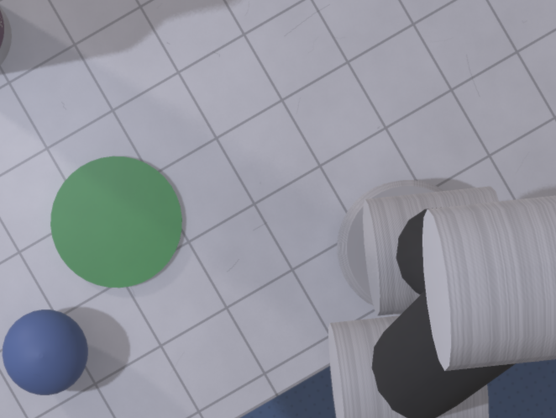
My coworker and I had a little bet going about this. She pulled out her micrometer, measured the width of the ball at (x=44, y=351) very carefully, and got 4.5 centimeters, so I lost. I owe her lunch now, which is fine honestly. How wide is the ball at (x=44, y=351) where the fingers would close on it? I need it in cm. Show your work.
Physical size = 4.5 cm (given)
Answer: 4.5 cm
